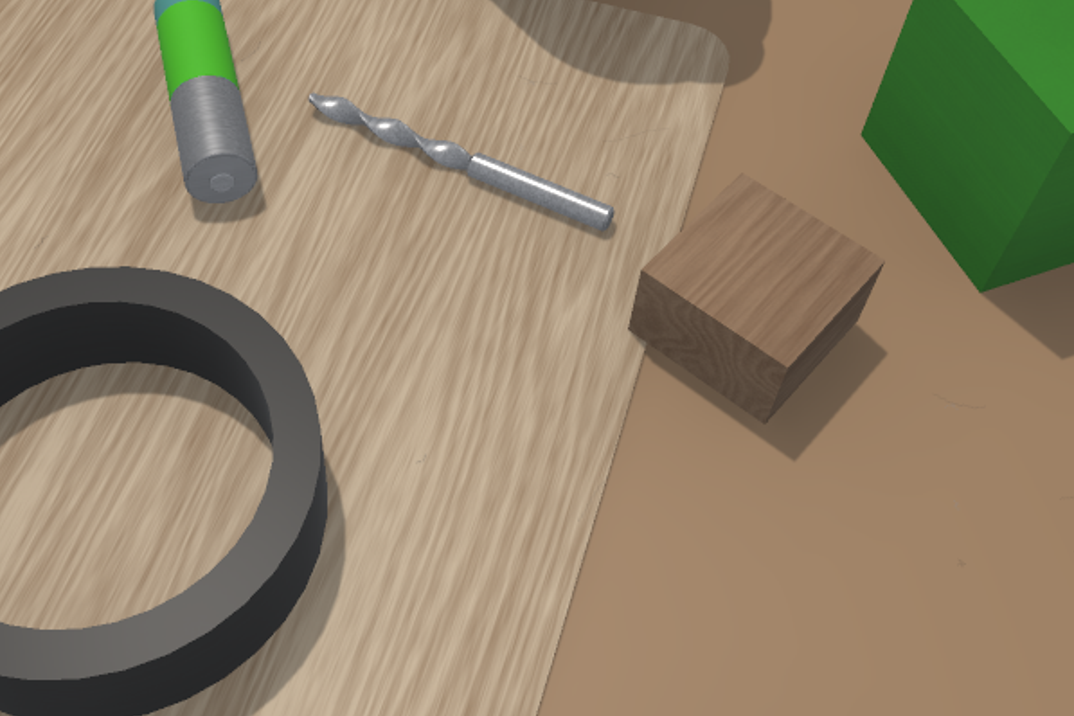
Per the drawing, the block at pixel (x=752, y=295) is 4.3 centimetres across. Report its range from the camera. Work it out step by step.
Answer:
Real size ≈ 4.3 cm (from the question)
Opposite edges: (674, 238), (832, 348)
Apparent size = √((832 - 674)² + (348 - 238)²) = 193 px
Focal length ≈ 1340 px
Distance from the camera = focal length × real size / apparent size = 1340 × 4.3 / 193 = 29.9 cm
